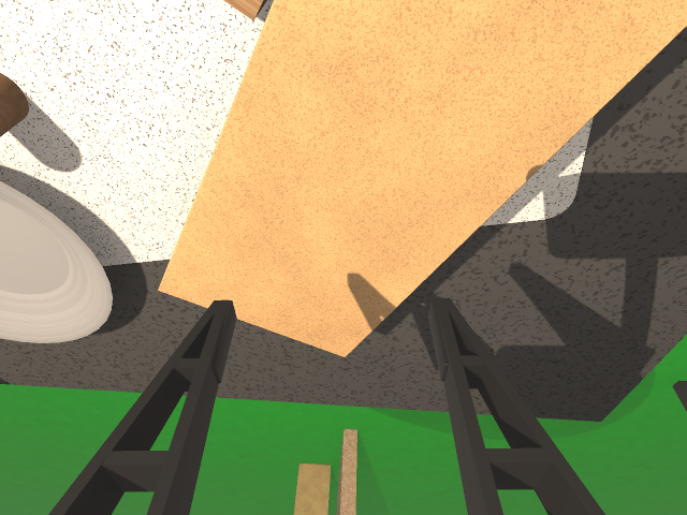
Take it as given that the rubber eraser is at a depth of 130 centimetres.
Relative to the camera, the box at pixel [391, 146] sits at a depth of 18.5 centimetres.
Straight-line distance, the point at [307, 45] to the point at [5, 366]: 46.7 centimetres.
